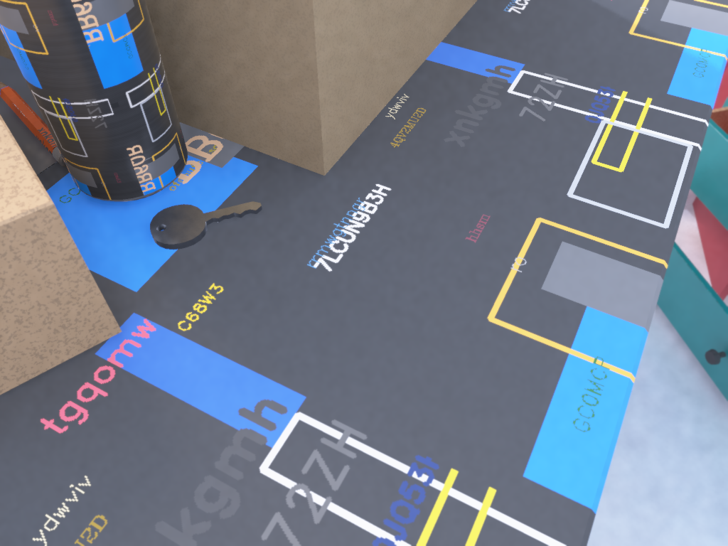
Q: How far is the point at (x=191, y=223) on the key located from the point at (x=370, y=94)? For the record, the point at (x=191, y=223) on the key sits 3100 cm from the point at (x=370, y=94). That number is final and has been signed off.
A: I think there's been a mix-up: it looks like 11 cm, not 3100 cm.
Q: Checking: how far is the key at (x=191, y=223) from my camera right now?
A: around 27 cm
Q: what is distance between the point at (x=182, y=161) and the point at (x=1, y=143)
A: around 9 cm
